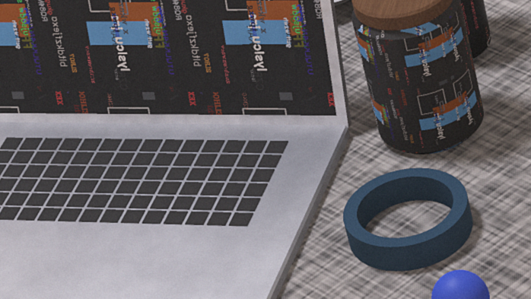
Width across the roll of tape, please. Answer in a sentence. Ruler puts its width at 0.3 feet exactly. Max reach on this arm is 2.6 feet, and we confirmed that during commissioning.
In reality, the roll of tape is 0.3 feet wide.
